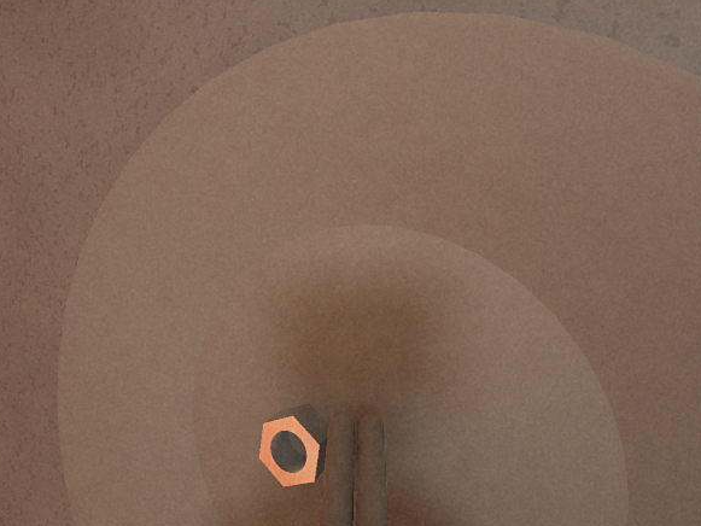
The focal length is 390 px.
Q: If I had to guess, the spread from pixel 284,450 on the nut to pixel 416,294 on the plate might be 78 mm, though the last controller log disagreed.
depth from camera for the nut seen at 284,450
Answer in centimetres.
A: Around 12.4cm.
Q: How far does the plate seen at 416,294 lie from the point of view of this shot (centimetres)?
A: Around 11cm.
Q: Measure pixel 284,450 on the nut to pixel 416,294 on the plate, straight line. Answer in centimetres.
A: Around 6.5cm.
